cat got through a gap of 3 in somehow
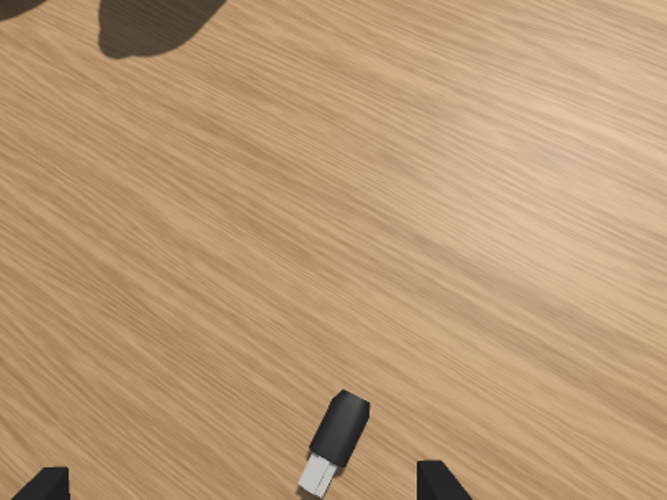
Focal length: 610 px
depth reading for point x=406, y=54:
12.5 in
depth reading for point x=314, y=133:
12.3 in
